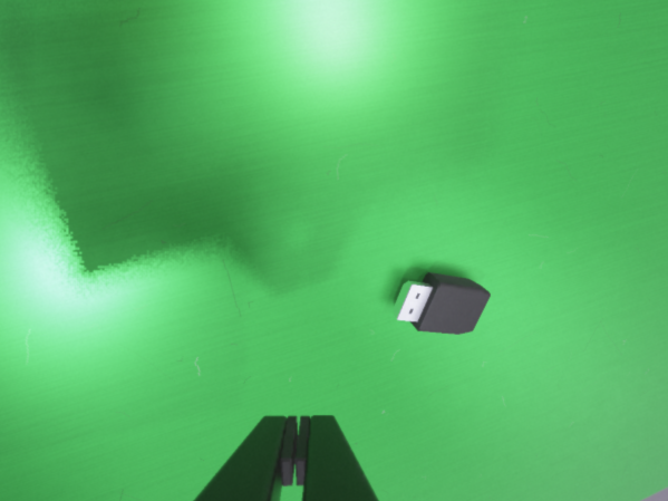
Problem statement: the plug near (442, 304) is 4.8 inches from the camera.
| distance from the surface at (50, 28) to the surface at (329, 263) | 2.9 inches. |
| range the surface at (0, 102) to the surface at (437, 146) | 3.5 inches. |
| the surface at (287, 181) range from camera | 3.9 inches. |
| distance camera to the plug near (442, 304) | 4.8 inches. |
